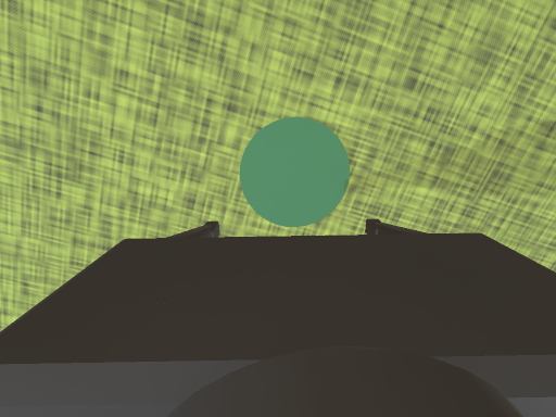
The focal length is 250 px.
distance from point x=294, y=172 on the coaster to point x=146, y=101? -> ~139 millimetres
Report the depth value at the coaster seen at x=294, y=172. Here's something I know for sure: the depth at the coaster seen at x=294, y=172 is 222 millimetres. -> 222 millimetres
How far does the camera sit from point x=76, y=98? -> ~204 millimetres
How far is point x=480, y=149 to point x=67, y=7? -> ~359 millimetres
